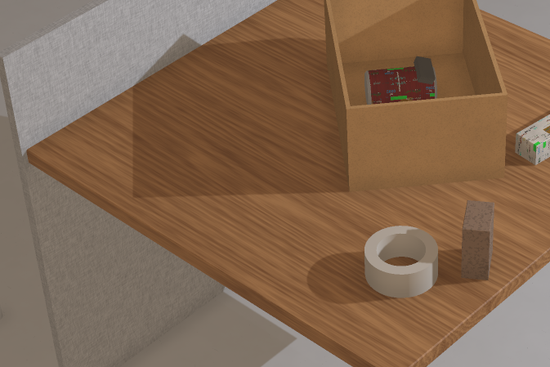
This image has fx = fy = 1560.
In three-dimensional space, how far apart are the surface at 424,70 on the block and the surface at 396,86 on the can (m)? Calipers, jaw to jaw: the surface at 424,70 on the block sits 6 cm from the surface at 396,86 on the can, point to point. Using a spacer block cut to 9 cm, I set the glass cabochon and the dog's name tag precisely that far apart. 0.06 m
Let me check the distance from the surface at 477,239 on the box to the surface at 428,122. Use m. 0.27 m
